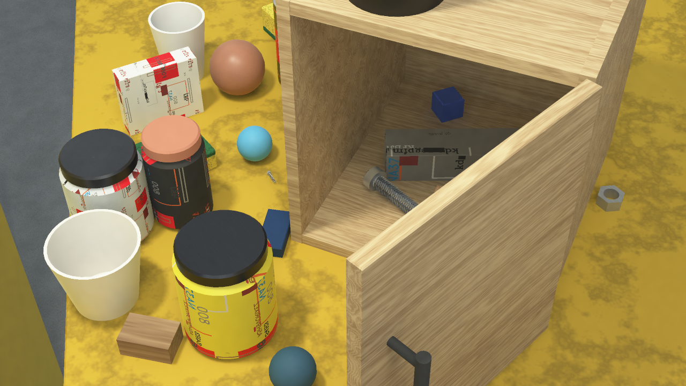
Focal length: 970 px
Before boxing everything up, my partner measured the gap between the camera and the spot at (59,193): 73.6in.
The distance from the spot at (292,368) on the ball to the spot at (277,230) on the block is 6in.
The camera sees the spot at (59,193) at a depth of 73.6in.
